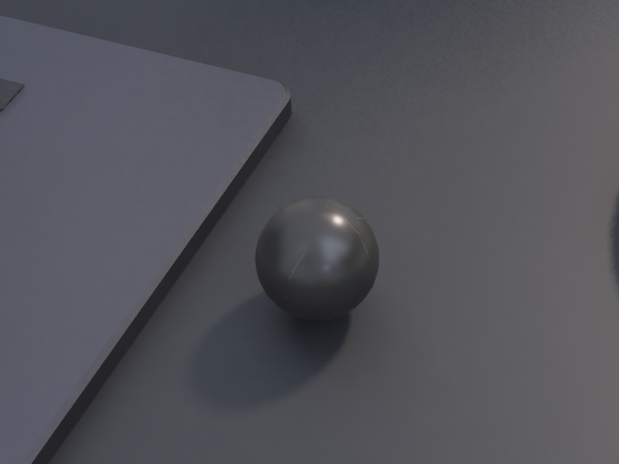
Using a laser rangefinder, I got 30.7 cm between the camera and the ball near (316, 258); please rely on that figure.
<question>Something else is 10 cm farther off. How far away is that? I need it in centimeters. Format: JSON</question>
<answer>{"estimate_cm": 40.7}</answer>
